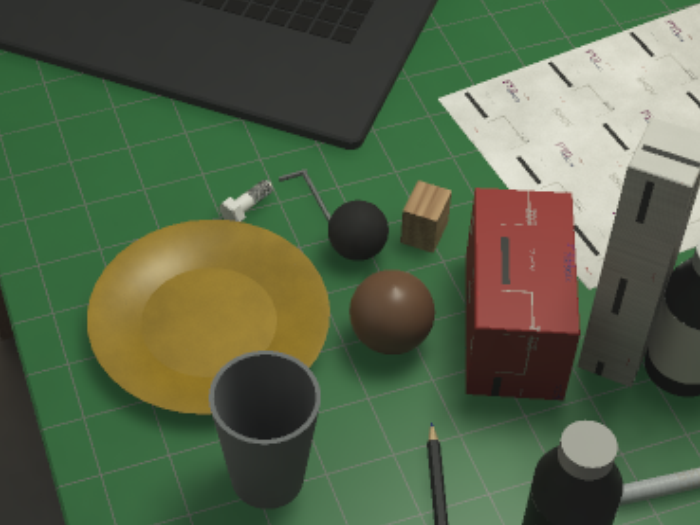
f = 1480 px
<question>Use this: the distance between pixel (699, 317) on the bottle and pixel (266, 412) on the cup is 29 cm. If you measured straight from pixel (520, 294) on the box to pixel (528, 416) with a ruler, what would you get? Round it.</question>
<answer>9 cm</answer>
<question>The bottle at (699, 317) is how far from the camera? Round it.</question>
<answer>99 cm</answer>
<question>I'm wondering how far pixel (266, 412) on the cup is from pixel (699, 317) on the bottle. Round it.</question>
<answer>29 cm</answer>
